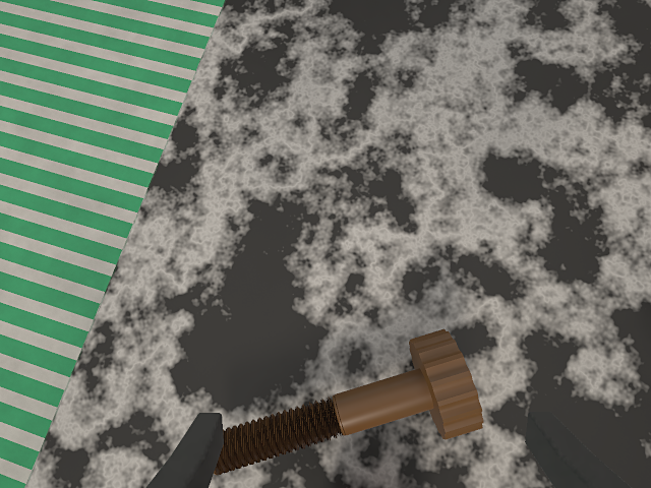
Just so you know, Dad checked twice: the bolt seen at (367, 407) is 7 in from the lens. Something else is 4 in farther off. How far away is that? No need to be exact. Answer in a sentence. Going by the figure you gave, it's 11 in.
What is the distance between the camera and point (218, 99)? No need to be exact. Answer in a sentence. That's 10 in.
